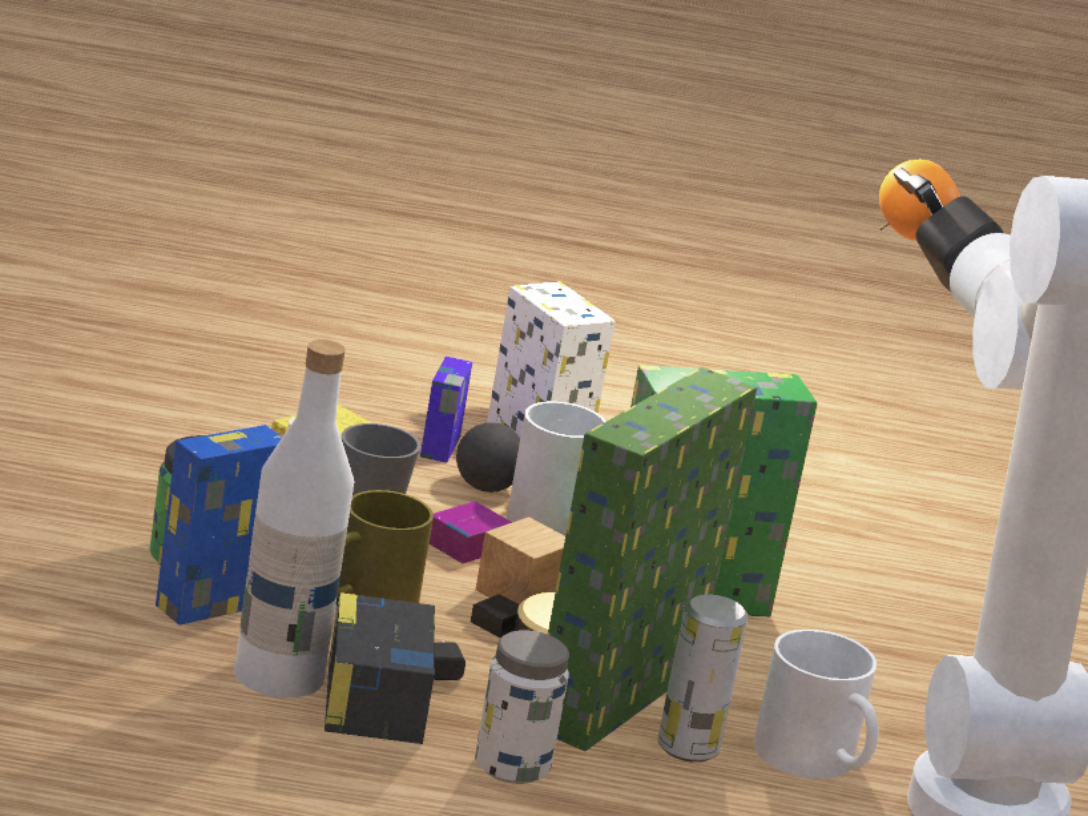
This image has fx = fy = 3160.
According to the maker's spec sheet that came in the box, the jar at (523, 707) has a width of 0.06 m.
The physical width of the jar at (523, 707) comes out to 0.06 m.
